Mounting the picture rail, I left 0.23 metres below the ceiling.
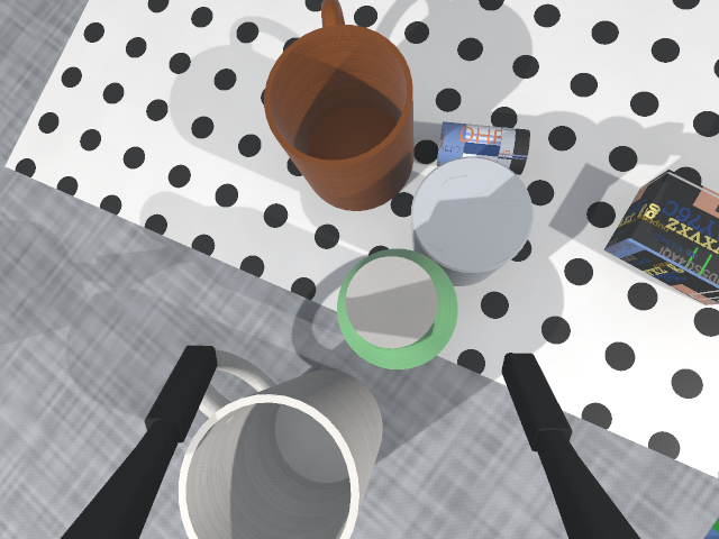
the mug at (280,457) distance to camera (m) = 0.267
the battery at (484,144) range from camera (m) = 0.258
